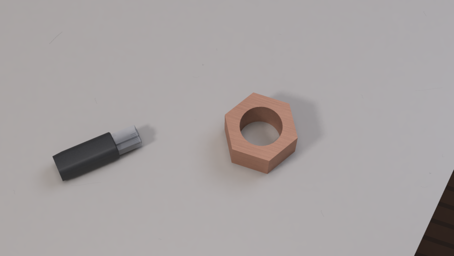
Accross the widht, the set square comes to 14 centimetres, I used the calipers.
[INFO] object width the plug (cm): 1.7
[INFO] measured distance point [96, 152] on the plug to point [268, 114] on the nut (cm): 10.3
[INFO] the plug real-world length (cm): 5.1
